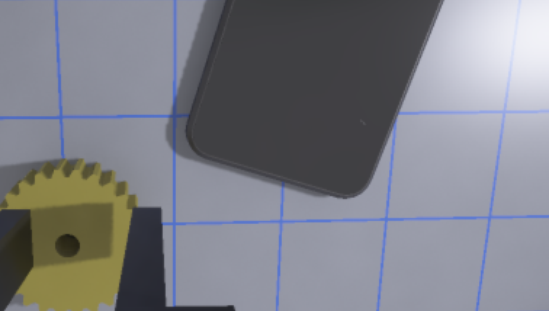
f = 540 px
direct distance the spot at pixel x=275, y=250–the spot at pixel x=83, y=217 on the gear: 7.7 cm
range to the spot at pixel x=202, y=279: 20.6 cm
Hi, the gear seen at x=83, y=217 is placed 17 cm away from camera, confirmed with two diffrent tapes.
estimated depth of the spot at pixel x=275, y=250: 21.2 cm
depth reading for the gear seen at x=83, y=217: 17 cm
